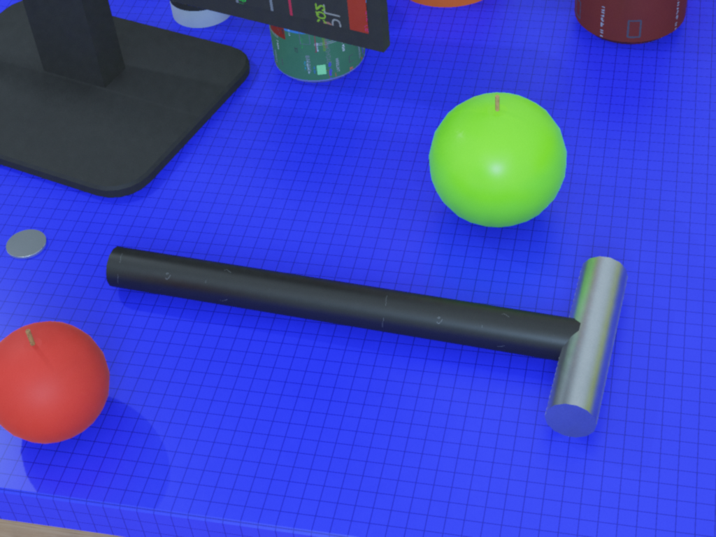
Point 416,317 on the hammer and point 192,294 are 13.5 centimetres apart.
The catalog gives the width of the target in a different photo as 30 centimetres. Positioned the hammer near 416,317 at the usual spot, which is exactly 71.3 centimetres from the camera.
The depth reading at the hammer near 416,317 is 71.3 centimetres.
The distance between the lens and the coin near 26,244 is 81.1 centimetres.
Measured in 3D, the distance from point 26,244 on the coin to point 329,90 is 23.8 centimetres.
